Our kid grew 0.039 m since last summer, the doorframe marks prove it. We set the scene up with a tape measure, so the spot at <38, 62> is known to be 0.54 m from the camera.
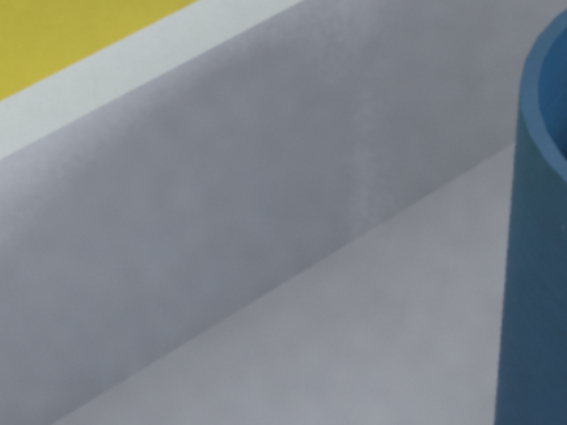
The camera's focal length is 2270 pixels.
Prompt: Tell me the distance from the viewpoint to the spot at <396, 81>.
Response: ~0.468 m.

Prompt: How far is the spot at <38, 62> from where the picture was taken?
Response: 0.54 m.

